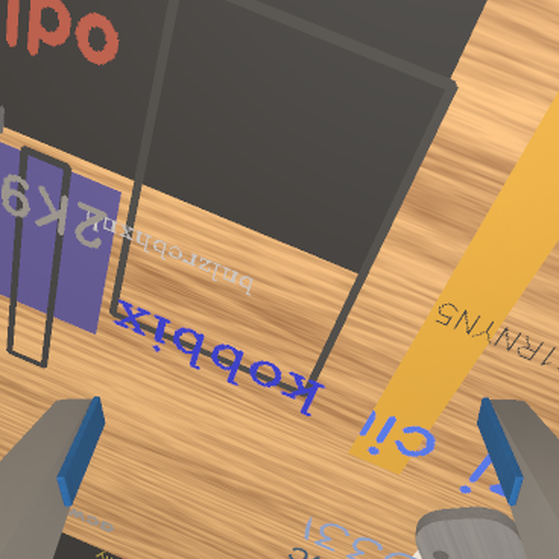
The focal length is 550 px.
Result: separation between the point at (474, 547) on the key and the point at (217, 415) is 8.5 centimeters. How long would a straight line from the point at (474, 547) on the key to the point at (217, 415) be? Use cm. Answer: No need to estimate: it's 8.5 centimeters.
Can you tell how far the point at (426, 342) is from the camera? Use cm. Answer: That's 13.7 centimeters.
